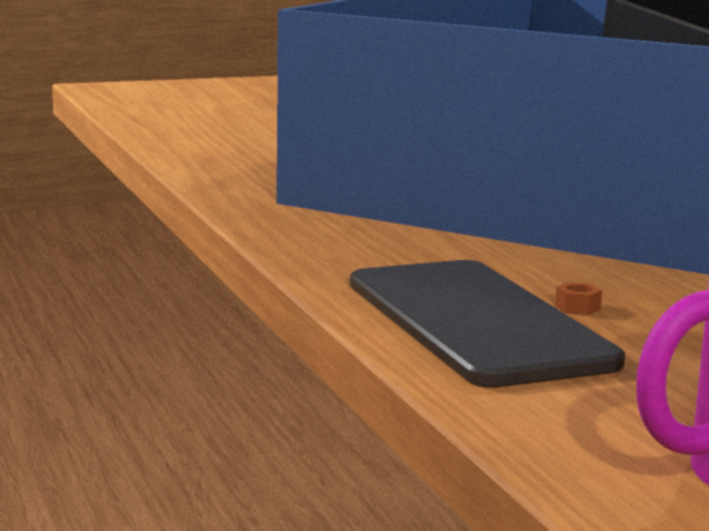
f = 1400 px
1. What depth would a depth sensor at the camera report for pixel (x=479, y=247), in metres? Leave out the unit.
0.787
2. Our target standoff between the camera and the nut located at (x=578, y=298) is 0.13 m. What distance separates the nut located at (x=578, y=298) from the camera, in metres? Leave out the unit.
0.673
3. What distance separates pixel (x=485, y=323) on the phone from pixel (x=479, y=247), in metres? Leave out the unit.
0.158
